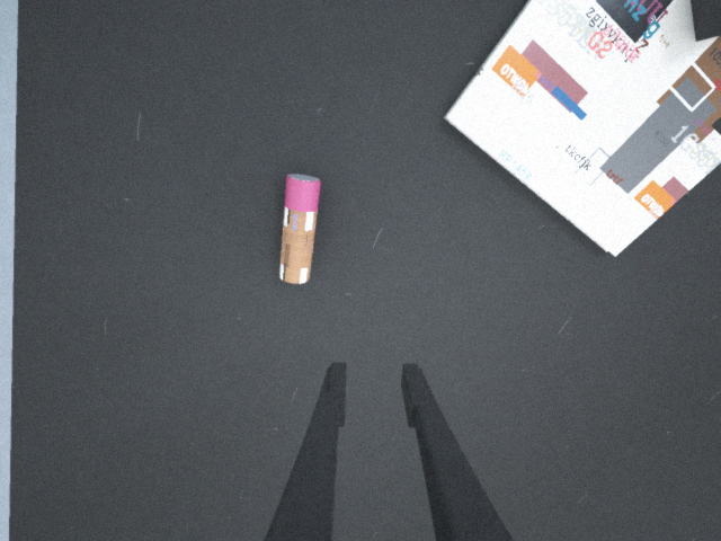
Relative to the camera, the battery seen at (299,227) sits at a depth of 20.2 cm.
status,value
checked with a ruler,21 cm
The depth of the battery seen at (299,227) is 21 cm.
